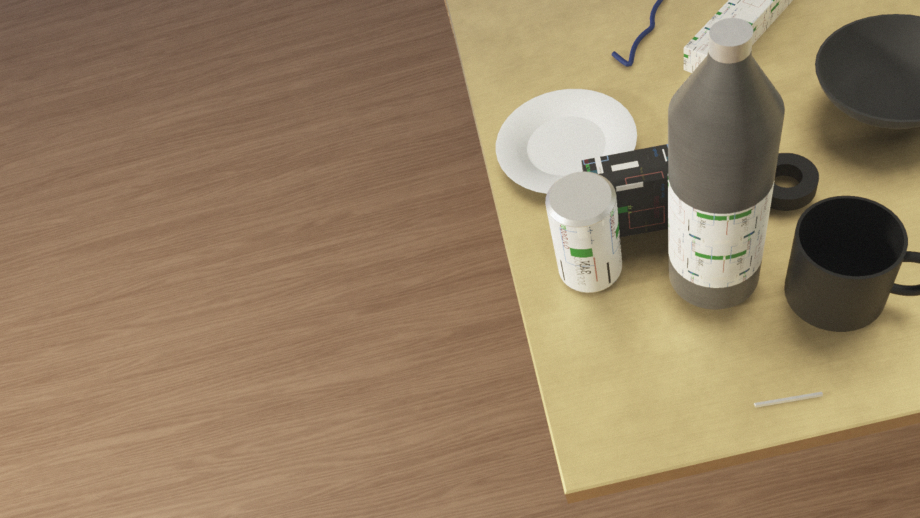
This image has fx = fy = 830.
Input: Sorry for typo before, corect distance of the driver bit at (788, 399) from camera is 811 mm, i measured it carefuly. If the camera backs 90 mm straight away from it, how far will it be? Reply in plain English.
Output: Going by the figure you gave, it's 901 mm.
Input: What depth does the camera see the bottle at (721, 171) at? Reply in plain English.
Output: 705 mm from the camera.
